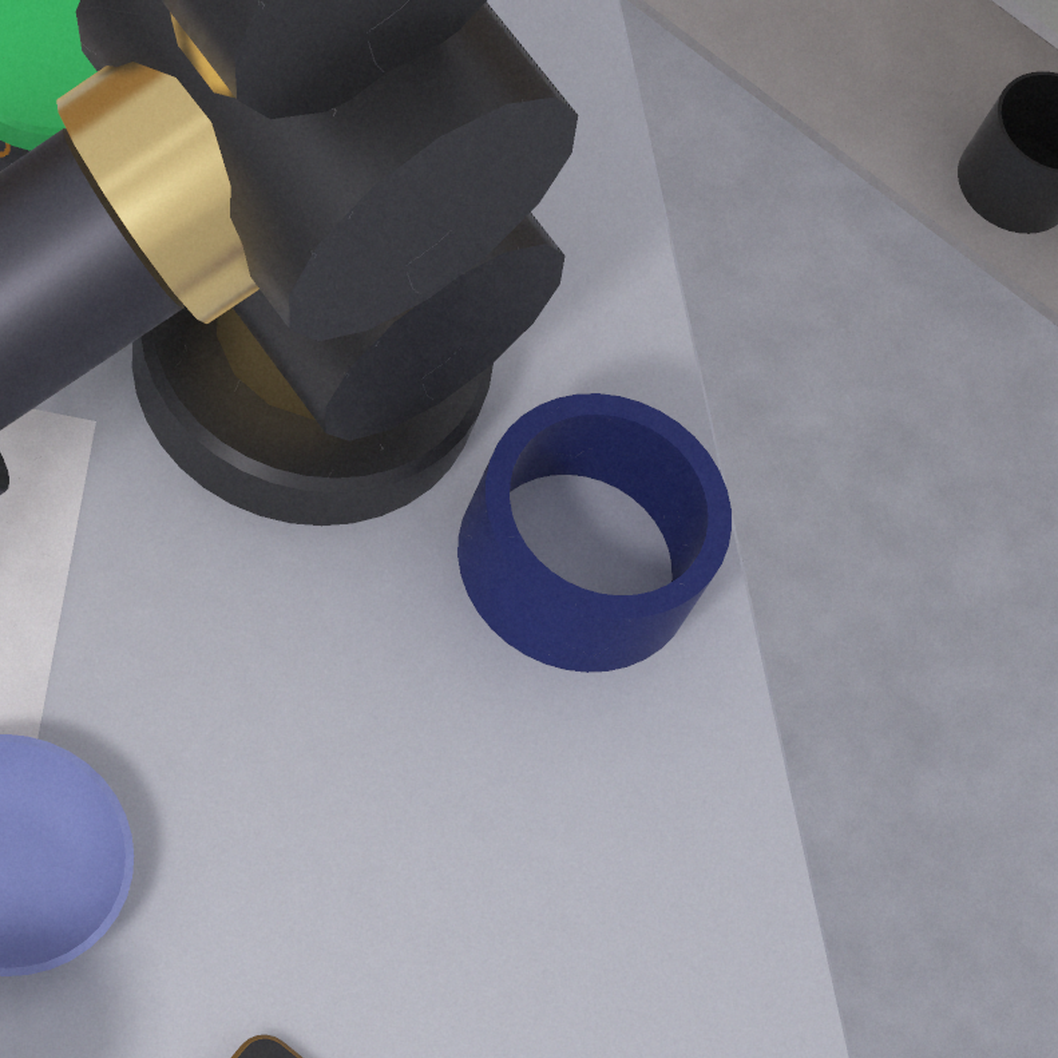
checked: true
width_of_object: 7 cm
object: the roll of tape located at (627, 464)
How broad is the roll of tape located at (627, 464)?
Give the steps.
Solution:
Physical span ≈ 7.0 cm, as given
No estimate is needed, so the answer is 7.0 cm.
